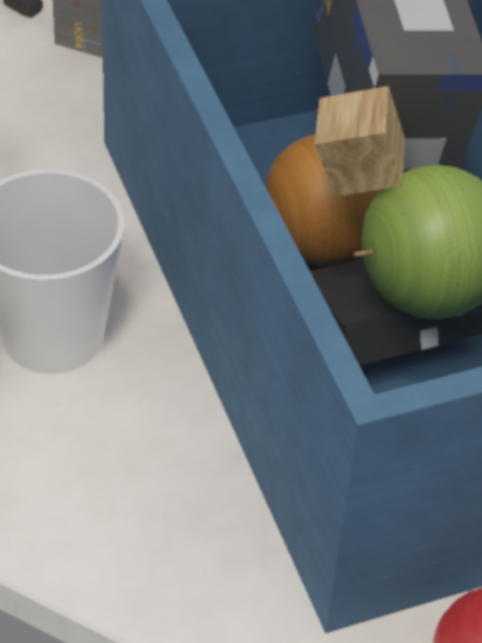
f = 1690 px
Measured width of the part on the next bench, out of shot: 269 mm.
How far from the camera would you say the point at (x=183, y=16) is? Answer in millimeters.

1011 mm

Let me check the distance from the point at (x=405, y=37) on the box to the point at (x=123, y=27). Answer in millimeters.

161 mm

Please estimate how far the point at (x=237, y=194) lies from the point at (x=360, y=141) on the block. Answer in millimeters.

83 mm

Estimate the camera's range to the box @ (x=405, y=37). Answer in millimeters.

926 mm

